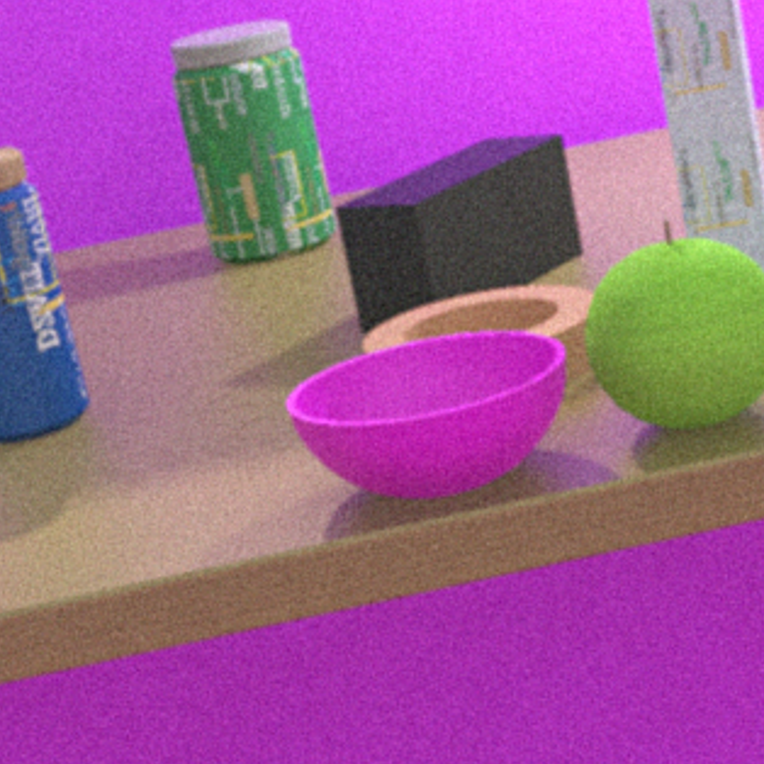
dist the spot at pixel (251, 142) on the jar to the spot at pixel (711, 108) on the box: 432 mm
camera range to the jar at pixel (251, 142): 1439 mm
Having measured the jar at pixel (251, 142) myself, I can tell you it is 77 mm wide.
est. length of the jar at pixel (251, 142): 143 mm
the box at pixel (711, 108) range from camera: 1090 mm
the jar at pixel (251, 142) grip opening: 77 mm
